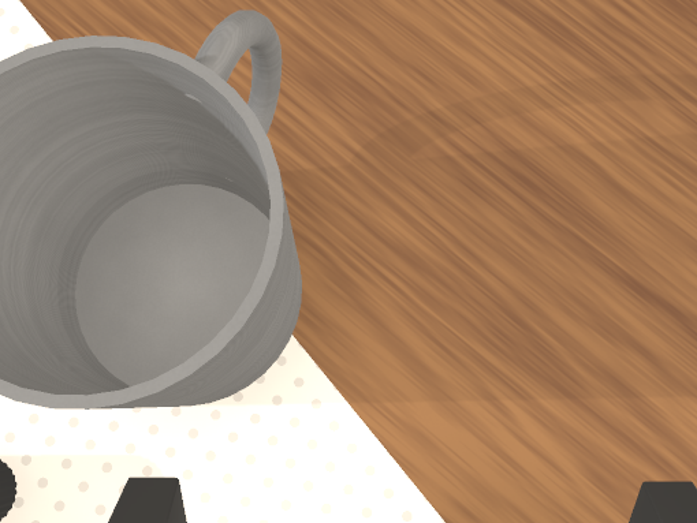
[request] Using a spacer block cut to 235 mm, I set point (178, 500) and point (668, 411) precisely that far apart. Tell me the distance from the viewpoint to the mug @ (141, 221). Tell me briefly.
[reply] Depth: 293 mm.
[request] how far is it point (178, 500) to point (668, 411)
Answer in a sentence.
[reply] No need to estimate: it's 235 mm.
